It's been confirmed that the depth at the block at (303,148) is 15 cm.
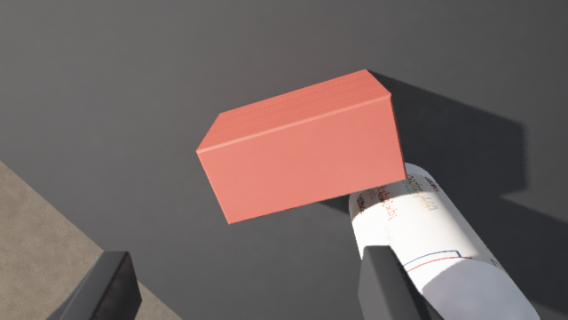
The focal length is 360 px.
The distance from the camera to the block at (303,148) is 15 cm.
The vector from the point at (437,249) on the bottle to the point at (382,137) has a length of 4.9 cm.
